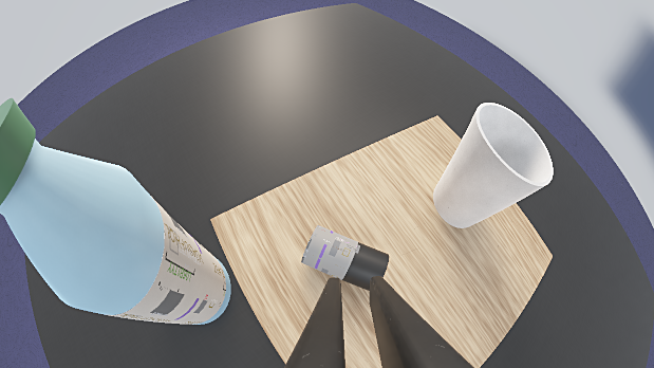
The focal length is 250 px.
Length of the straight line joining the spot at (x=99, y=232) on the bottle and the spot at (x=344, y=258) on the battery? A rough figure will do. The Euclidean distance from the spot at (x=99, y=232) on the bottle to the spot at (x=344, y=258) on the battery measures 15 cm.
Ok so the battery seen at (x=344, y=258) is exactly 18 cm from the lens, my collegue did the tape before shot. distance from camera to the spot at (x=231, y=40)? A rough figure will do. The depth at the spot at (x=231, y=40) is 40 cm.
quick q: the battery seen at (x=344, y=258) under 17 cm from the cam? no
